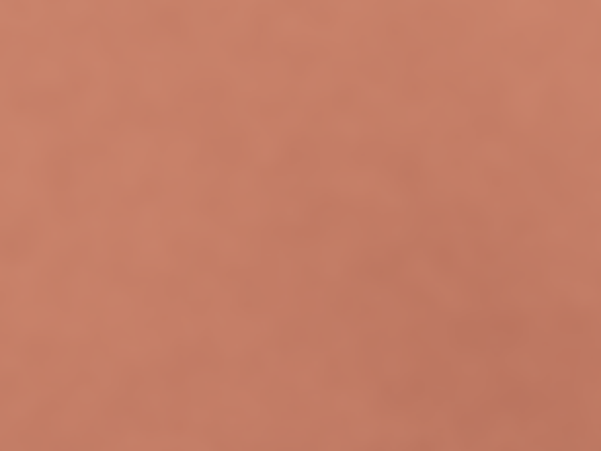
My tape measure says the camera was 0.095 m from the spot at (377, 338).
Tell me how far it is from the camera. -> 0.095 m
